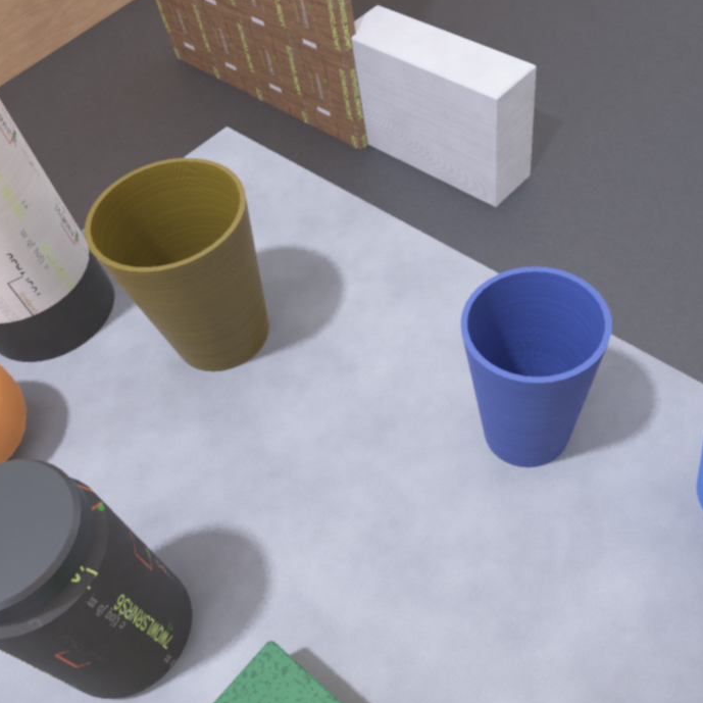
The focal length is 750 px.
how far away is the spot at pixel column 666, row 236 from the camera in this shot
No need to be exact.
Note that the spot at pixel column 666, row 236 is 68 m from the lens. That 68 m doesn't fit this picture. I'd estimate 68 inches.
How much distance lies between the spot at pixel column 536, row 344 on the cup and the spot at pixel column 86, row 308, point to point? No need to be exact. 11 inches
